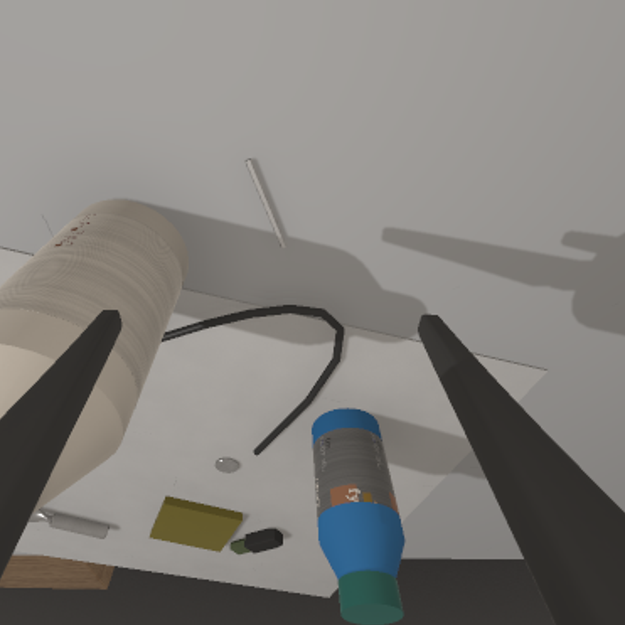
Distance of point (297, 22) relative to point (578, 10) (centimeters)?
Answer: ~9.9 cm.
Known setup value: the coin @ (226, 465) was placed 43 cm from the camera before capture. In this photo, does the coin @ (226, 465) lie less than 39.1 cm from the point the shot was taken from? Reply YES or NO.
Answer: NO.
